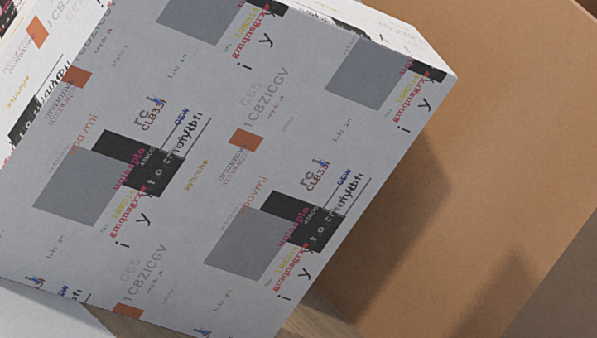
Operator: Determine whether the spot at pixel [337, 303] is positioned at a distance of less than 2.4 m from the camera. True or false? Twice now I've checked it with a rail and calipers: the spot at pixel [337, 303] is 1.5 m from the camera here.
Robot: true
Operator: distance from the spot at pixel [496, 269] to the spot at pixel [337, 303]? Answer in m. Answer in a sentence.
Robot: It comes to 0.1 m.
